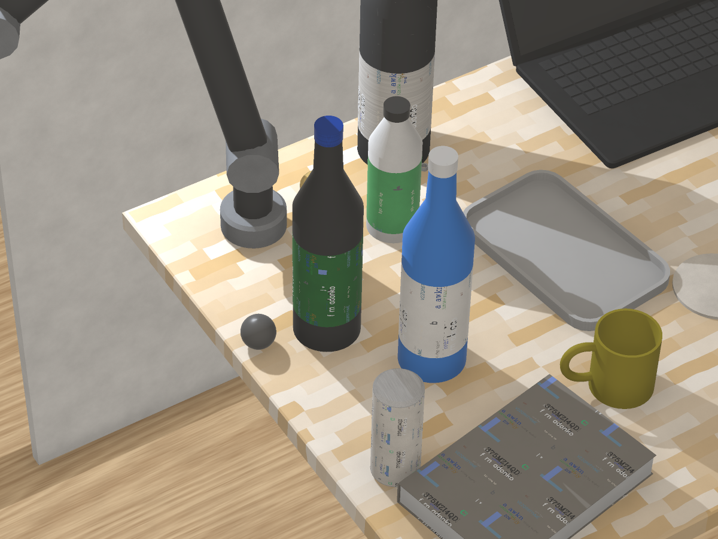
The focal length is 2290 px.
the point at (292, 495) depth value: 3.43 meters
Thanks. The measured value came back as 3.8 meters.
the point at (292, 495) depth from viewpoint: 3.8 meters
